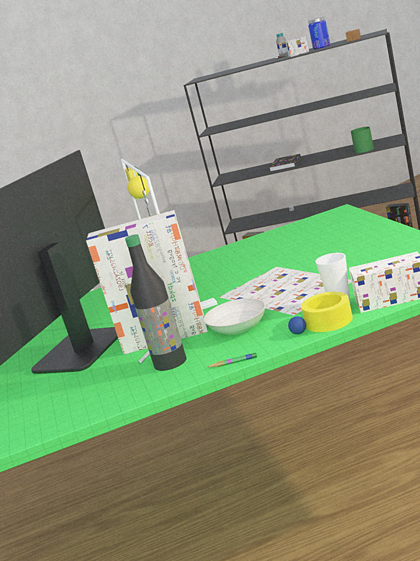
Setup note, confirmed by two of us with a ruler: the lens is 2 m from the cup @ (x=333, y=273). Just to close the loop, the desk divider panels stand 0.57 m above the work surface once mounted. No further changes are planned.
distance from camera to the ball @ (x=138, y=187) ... 2.4 m.
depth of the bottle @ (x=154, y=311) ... 1.9 m.
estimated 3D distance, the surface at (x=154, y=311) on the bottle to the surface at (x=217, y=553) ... 1.1 m.
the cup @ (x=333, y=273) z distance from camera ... 2 m.
